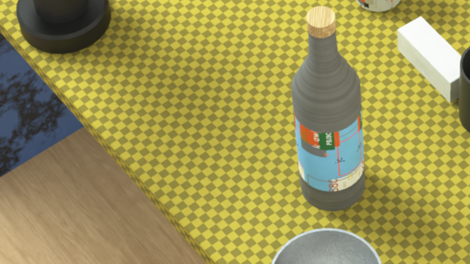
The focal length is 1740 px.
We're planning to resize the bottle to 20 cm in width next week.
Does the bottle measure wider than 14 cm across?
No.
